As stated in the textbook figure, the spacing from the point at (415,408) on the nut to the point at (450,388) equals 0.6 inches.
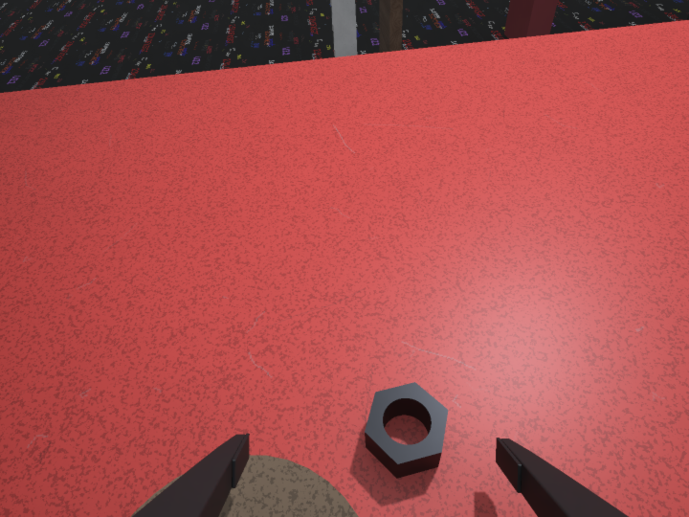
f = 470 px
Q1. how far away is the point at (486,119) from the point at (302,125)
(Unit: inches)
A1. 3.6 inches.

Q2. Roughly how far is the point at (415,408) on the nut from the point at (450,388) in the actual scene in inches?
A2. 0.6 inches.

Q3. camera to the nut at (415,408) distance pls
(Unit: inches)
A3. 5 inches.

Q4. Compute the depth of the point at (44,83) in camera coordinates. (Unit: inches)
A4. 58.4 inches.

